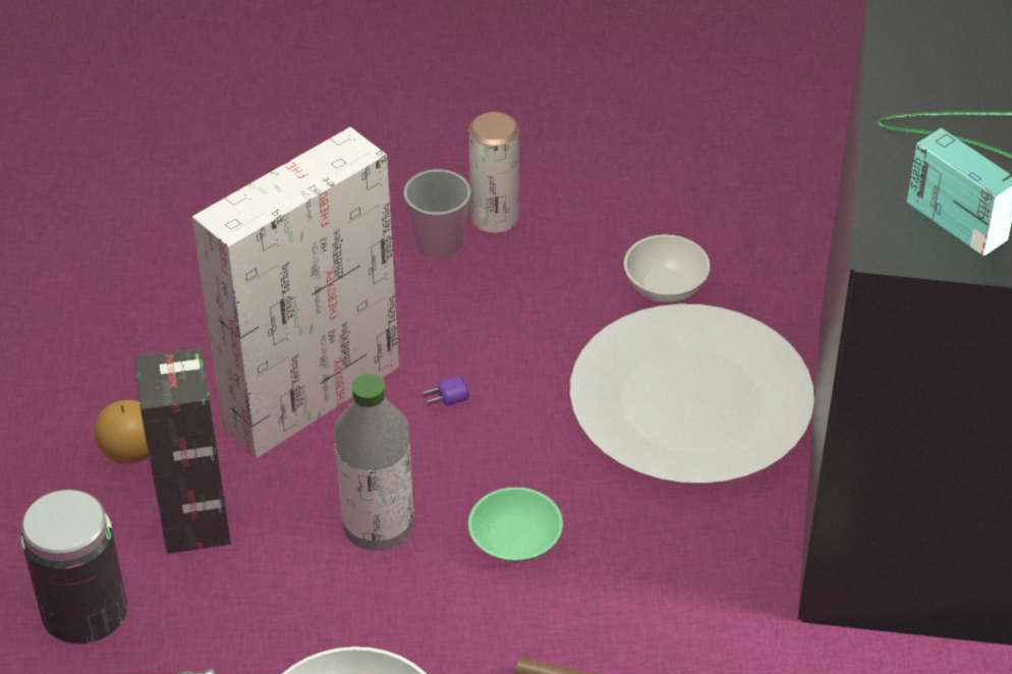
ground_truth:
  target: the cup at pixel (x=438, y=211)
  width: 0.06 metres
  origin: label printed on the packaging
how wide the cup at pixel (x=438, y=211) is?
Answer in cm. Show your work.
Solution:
Actual span = 6.0 cm (from the question)
No estimate is needed, so the answer is 6.0 cm.
